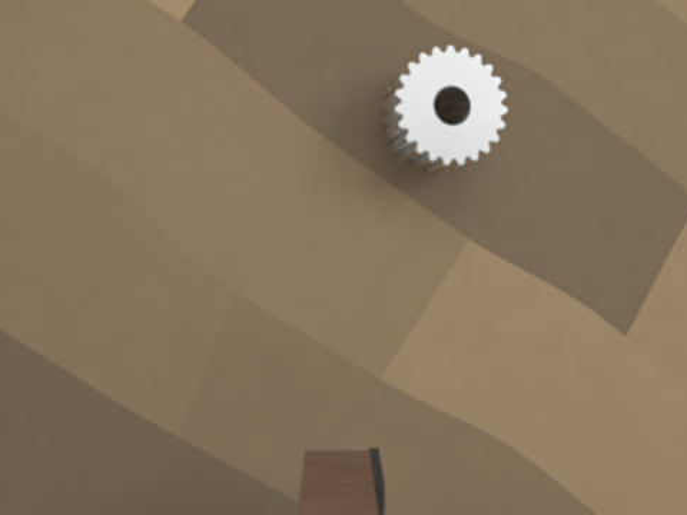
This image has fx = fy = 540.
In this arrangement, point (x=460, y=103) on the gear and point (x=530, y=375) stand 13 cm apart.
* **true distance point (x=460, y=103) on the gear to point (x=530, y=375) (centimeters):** 13
